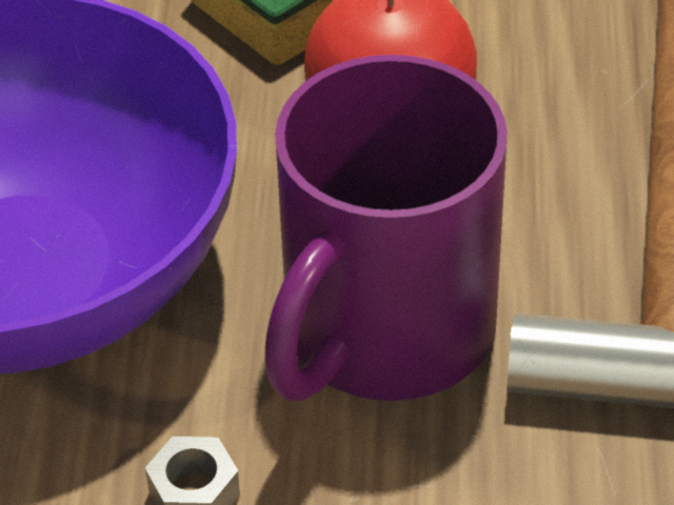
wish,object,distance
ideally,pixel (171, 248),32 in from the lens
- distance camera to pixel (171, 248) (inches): 28
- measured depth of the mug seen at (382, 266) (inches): 25
